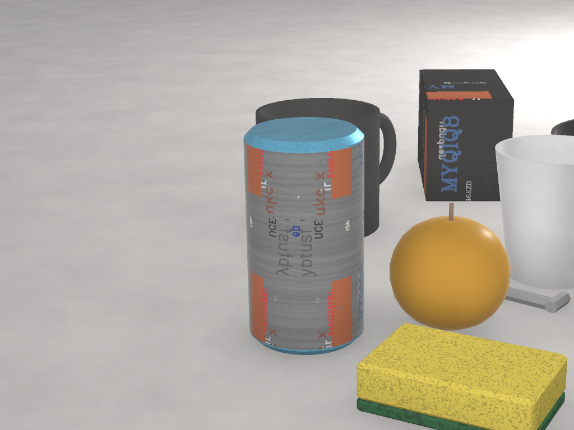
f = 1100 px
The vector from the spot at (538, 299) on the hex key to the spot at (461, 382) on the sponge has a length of 16.5 cm.
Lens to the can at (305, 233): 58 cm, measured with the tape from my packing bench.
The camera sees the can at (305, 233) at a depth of 58 cm.
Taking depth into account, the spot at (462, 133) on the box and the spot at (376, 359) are 35.3 cm apart.
